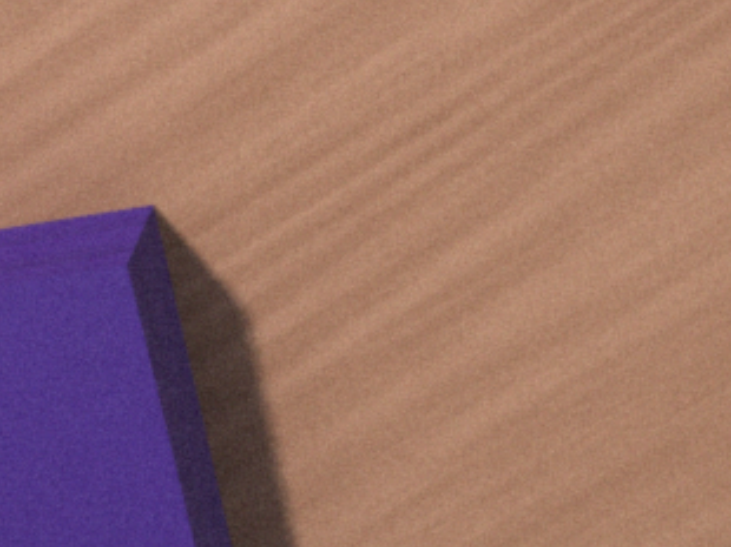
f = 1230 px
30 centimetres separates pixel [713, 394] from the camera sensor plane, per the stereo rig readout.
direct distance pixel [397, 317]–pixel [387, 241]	2 centimetres
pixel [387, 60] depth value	27 centimetres
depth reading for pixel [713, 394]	30 centimetres
